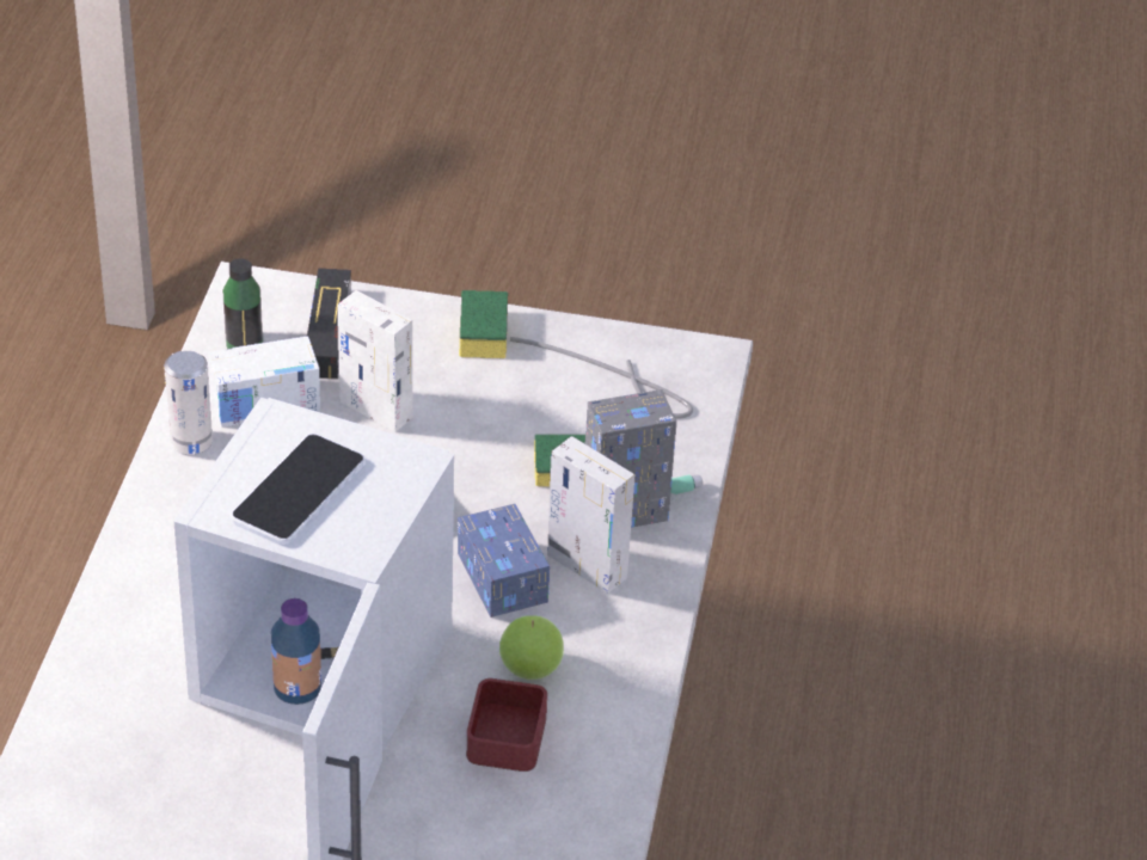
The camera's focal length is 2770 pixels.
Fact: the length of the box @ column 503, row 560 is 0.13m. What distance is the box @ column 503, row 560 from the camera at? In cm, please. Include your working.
Actual size = 13.0 cm (from the question)
Edges: (479, 512), (527, 607)
Apparent size = sqrt((527 - 479)^2 + (607 - 512)^2) = 106 px
Distance from the camera = focal length * actual size / apparent size = 2770 * 13.0 / 106 = 339.7 cm
